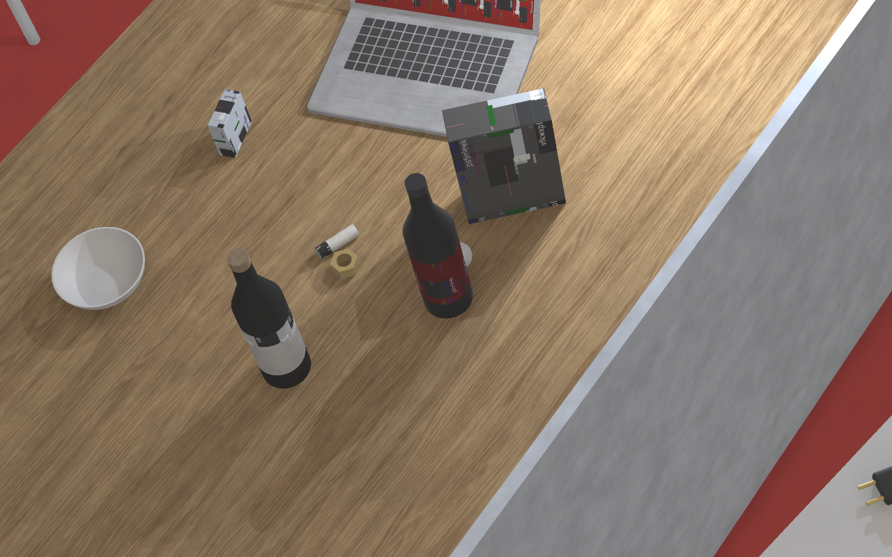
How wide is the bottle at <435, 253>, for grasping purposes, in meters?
around 0.07m

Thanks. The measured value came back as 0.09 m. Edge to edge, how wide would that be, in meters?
0.09m

